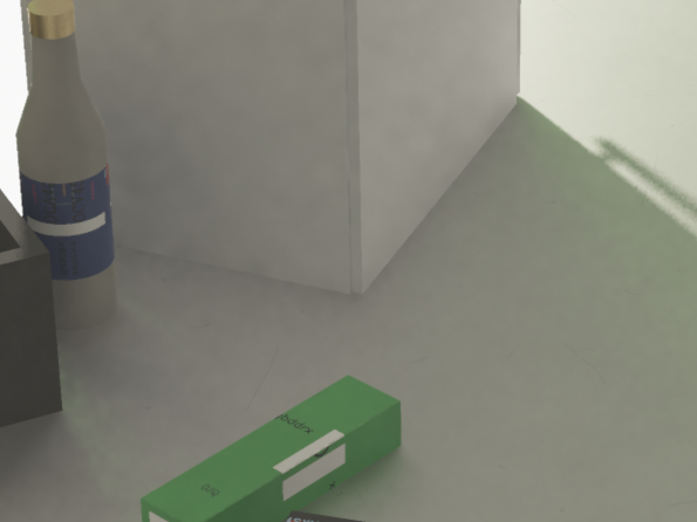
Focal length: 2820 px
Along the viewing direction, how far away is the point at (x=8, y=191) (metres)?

2.1

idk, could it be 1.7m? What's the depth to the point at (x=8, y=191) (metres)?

2.1

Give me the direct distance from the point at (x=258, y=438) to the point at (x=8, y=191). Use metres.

0.4

